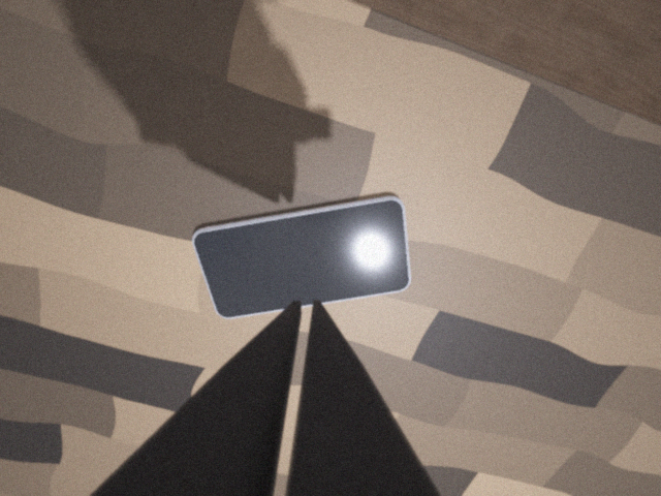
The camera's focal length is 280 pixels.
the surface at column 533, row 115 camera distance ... 175 millimetres
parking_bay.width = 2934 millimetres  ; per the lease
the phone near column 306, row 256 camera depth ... 194 millimetres
